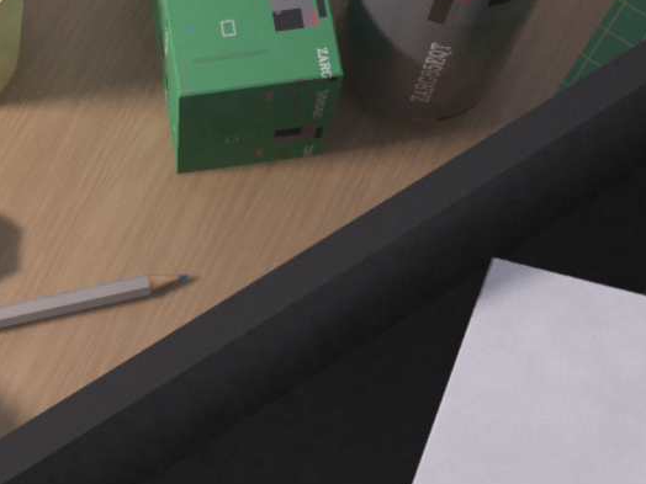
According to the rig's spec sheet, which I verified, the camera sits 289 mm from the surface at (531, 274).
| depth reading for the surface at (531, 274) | 289 mm |
